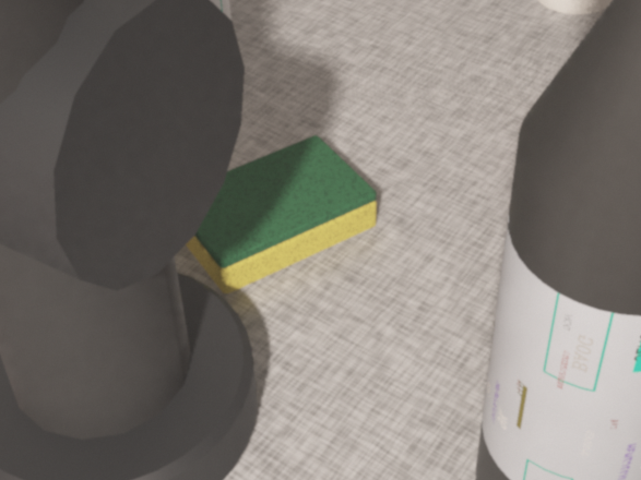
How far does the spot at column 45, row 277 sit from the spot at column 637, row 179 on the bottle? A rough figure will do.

20 centimetres.

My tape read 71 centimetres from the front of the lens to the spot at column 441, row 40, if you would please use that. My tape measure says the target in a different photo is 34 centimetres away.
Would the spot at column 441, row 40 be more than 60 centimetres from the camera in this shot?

Yes.

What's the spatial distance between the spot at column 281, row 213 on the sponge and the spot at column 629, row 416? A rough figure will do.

24 centimetres.

